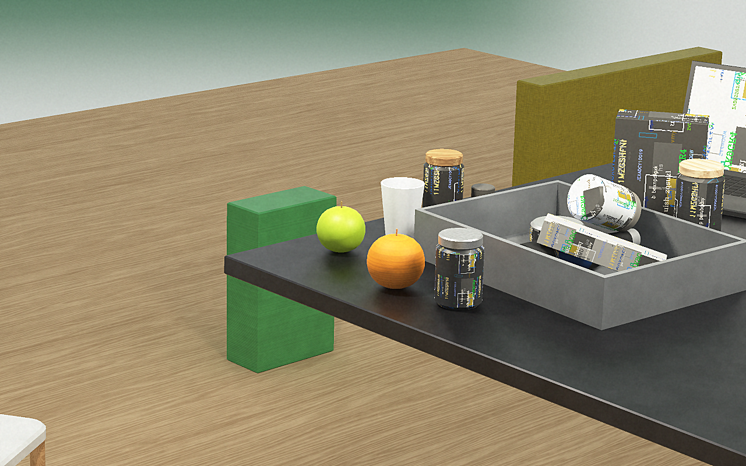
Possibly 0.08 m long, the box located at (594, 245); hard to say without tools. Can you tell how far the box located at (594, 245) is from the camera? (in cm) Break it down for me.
True size ≈ 15.8 cm
Edge pixels: (541, 227), (646, 264)
Size in the image = √((646 − 541)² + (264 − 227)²) = 111 px
Focal length ≈ 1860 px
Distance from the camera = focal length × true size / size in the image = 1860 × 15.8 / 111 = 264.8 cm
